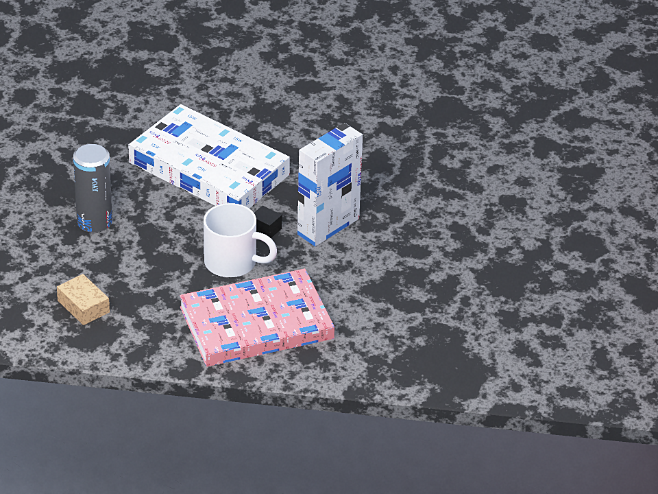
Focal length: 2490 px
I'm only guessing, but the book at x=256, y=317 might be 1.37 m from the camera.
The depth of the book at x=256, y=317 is 3.55 m.
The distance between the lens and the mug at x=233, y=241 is 3.6 m.
